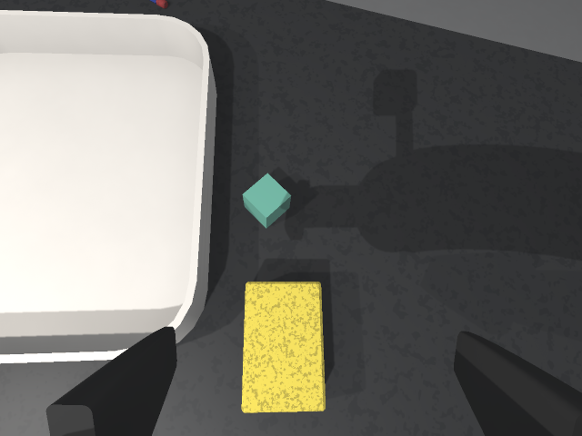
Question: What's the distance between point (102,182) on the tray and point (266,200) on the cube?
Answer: about 15.2 centimeters

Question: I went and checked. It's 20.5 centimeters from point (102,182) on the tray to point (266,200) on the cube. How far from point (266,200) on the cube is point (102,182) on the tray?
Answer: 20.5 centimeters

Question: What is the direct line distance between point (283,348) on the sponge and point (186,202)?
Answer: about 20.7 centimeters

